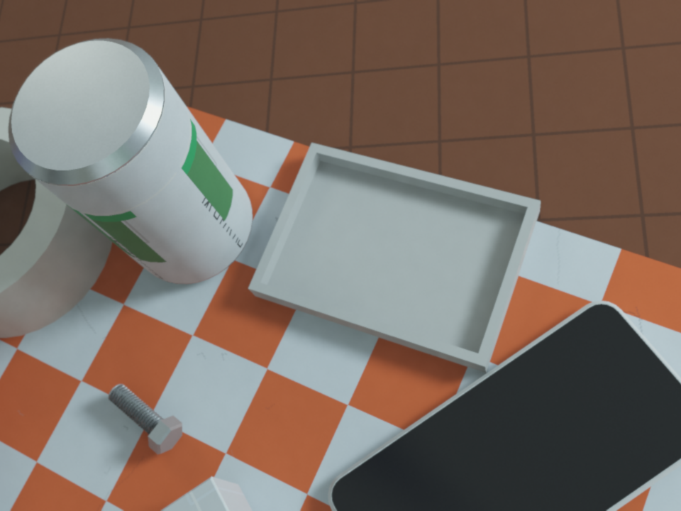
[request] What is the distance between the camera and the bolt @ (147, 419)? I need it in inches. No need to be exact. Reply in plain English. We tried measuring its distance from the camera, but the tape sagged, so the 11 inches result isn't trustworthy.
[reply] The bolt @ (147, 419) sits about 14 inches away.
